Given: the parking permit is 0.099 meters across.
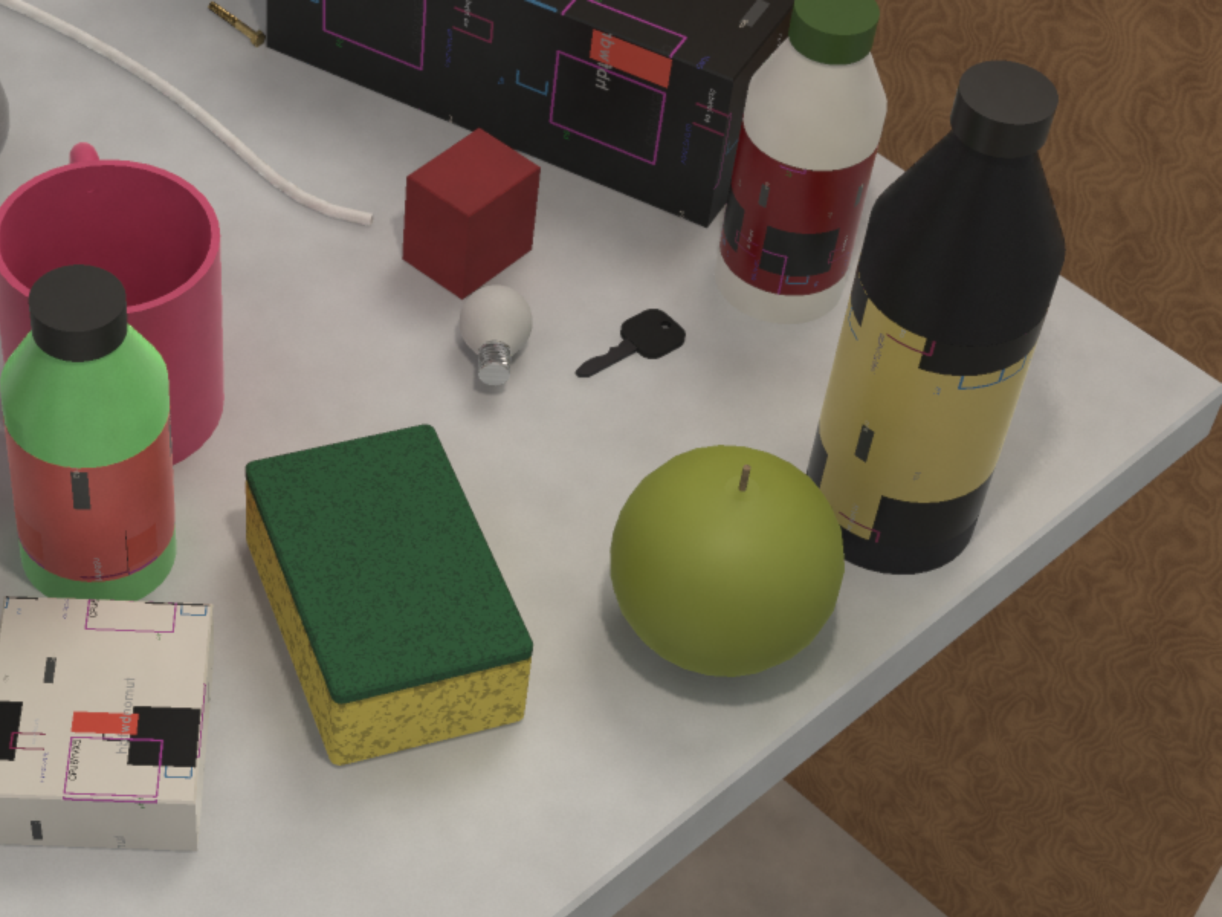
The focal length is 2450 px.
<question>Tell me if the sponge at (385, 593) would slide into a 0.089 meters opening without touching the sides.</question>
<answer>yes</answer>
